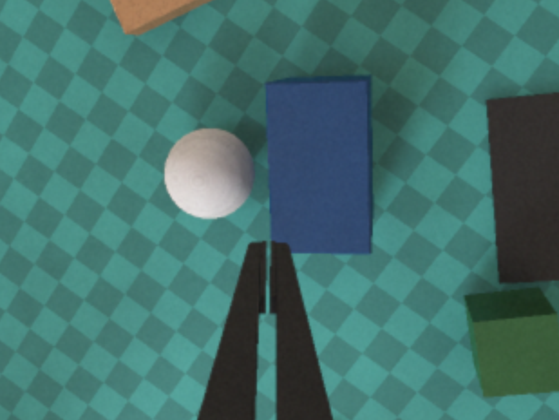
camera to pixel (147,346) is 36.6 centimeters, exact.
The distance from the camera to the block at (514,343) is 30.1 centimeters.
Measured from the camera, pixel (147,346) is 36.6 centimeters away.
